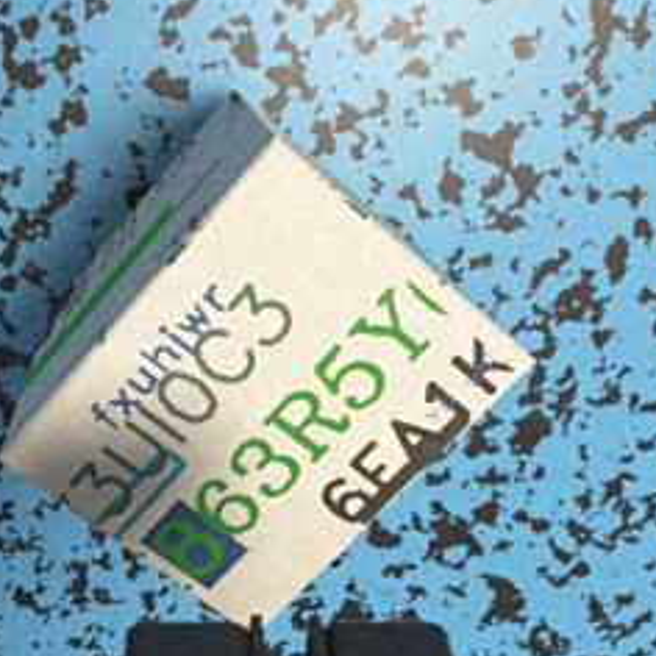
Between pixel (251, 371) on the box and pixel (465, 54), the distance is 11.5 cm.
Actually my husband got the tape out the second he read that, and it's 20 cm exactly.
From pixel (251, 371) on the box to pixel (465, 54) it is 20 cm.
